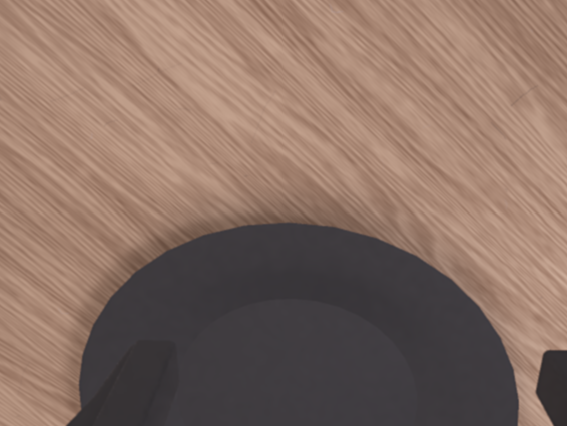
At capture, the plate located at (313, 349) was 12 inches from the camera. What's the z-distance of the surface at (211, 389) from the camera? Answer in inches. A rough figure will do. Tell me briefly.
That's 13 inches.
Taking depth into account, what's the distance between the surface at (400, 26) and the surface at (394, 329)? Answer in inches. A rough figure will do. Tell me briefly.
It comes to 6 inches.
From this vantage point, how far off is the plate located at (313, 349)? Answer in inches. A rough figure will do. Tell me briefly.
From what you told me, 12 inches.
